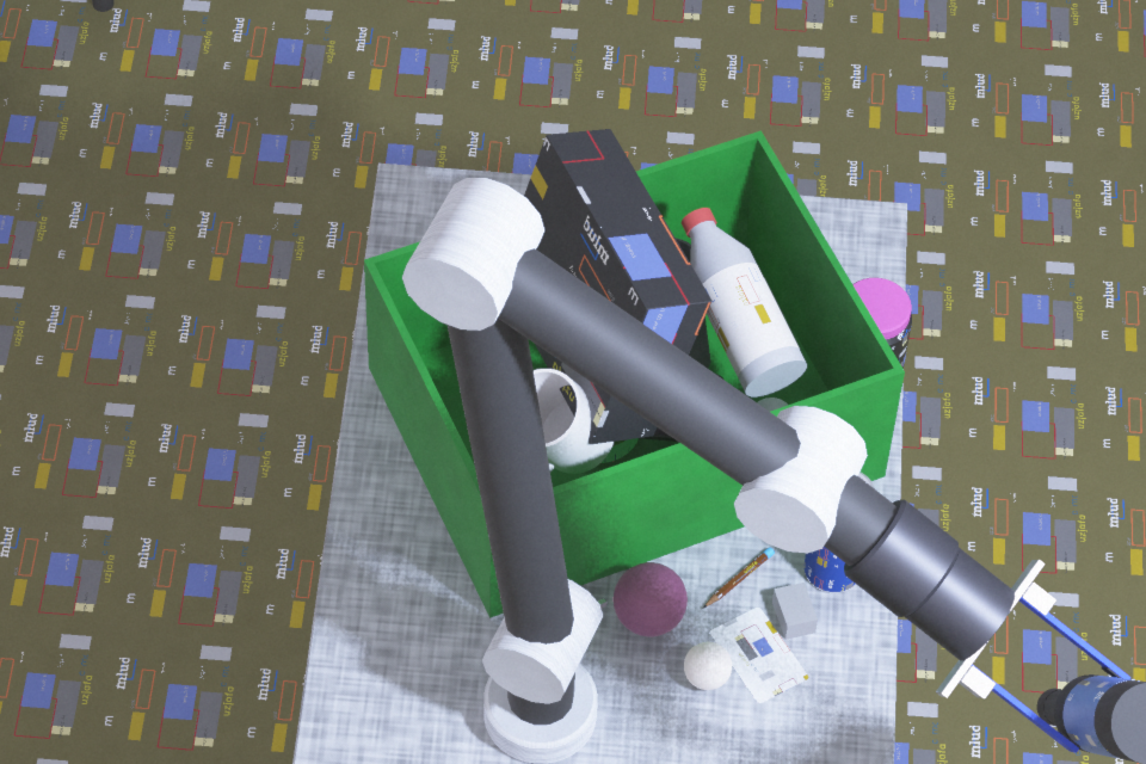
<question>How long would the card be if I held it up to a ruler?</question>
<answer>0.3 feet</answer>
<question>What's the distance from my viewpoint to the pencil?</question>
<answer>9.8 feet</answer>
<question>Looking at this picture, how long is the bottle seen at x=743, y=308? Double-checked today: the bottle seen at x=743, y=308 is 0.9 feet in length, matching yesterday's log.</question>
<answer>0.9 feet</answer>
